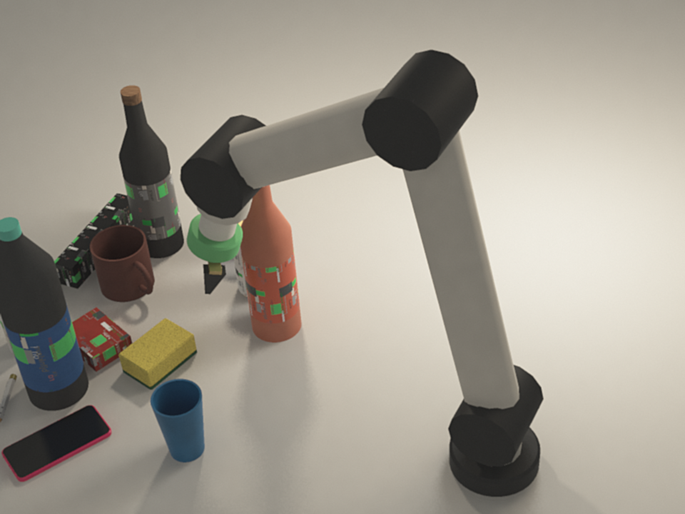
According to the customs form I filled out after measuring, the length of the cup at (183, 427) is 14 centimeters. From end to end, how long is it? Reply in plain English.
Along its longest axis, the cup at (183, 427) measures 14 centimeters.
